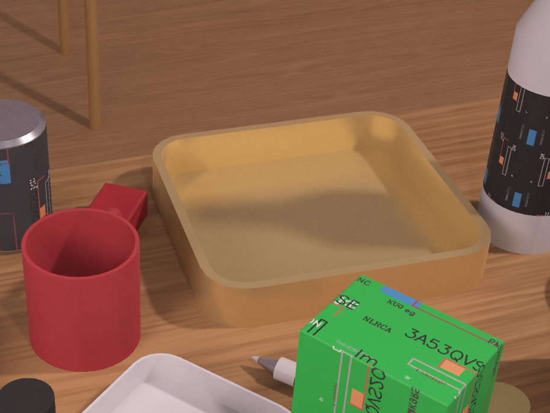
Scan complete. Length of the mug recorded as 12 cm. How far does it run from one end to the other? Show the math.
Physical size ≈ 12.0 cm (from the question)
Answer: 12.0 cm
